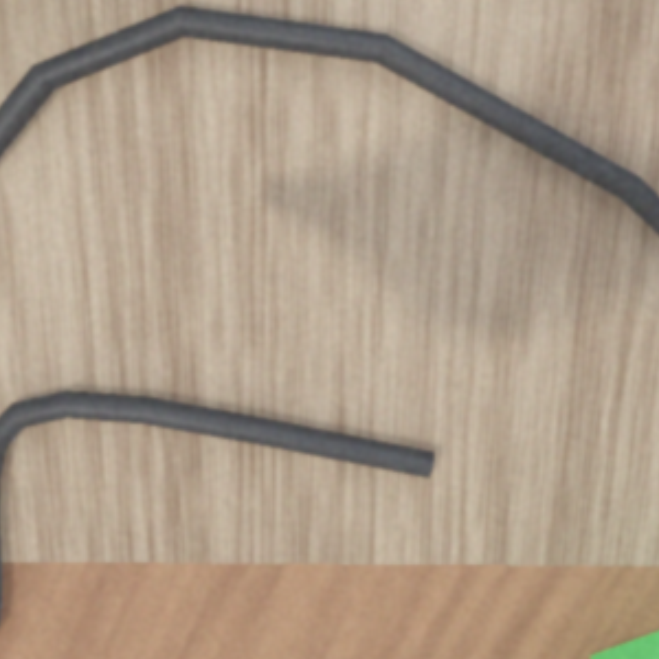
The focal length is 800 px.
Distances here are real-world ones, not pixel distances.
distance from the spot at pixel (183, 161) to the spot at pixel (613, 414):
0.11 metres
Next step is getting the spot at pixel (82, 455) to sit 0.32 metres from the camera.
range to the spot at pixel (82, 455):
0.19 metres
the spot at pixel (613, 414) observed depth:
0.18 metres
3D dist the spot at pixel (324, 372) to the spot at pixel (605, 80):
0.08 metres
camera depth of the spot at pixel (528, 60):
0.15 metres
